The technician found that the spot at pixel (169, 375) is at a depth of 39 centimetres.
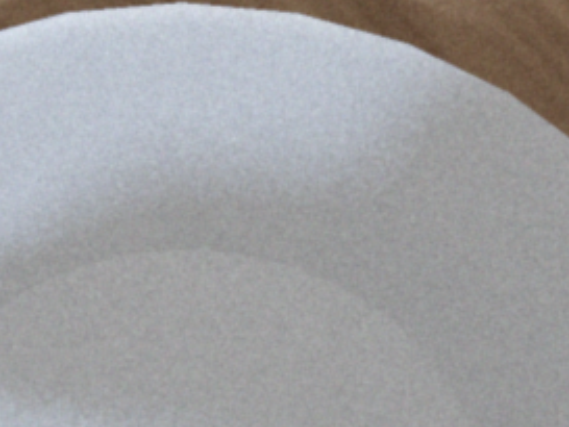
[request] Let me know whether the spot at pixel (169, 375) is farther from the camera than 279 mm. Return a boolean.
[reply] true
